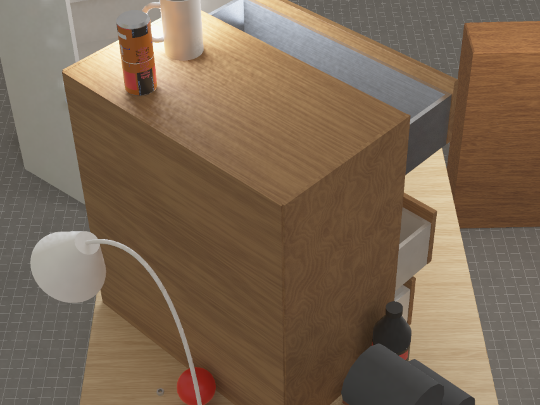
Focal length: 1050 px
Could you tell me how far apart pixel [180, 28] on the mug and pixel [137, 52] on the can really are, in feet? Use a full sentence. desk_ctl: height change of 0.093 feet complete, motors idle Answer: The segment joining pixel [180, 28] on the mug and pixel [137, 52] on the can has a length of 0.4 feet.
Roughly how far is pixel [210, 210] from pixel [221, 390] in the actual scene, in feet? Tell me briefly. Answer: The 3D distance between pixel [210, 210] and pixel [221, 390] comes to 1.5 feet.
